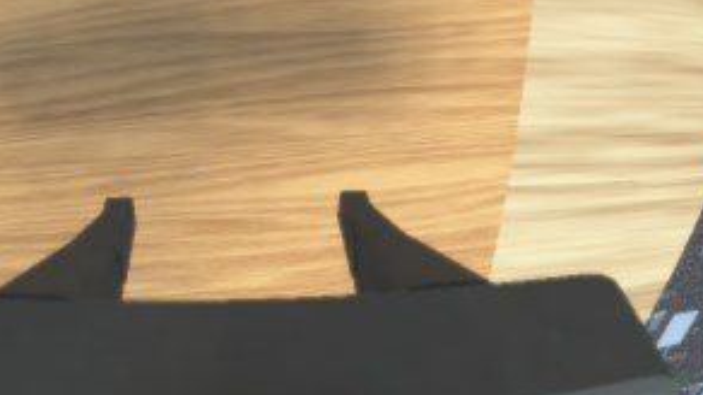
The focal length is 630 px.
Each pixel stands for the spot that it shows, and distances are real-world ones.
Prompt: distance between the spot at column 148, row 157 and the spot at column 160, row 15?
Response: Roughly 5.4 cm in a straight line.

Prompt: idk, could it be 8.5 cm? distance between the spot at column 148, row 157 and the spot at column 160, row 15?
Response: That's roughly 5.4 cm.

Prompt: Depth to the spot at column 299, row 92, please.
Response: Around 21 cm.

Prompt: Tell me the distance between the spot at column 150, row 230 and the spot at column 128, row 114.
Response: About 5.1 cm, straight-line.

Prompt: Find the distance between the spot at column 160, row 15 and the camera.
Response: About 18.4 cm.

